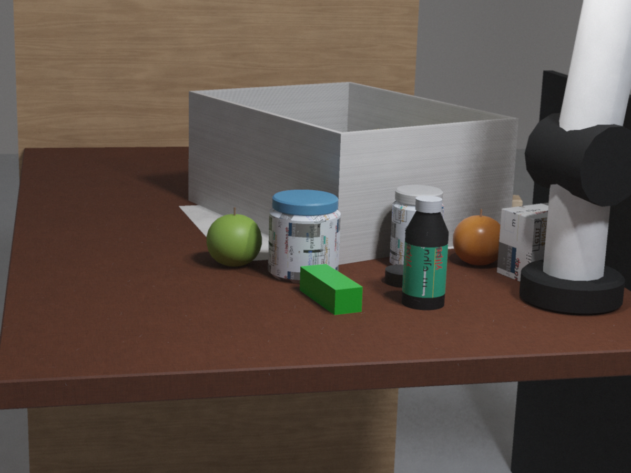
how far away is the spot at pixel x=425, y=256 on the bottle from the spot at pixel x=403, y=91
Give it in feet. ~3.4 feet
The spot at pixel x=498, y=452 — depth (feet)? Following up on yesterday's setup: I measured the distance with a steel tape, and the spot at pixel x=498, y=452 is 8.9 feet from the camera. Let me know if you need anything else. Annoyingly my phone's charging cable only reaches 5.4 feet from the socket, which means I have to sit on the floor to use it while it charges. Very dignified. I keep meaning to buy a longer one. 8.9 feet
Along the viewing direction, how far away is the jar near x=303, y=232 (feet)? ~4.6 feet
